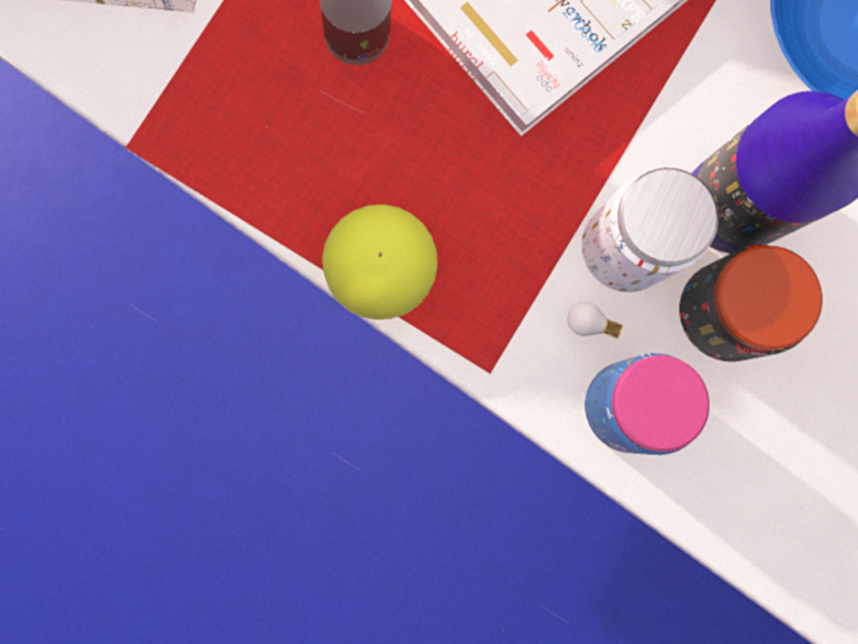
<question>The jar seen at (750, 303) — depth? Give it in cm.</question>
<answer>Approximately 88.5 cm.</answer>
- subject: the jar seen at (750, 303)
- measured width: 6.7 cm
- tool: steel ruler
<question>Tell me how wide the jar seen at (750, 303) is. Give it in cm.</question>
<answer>That's given as 6.7 cm.</answer>
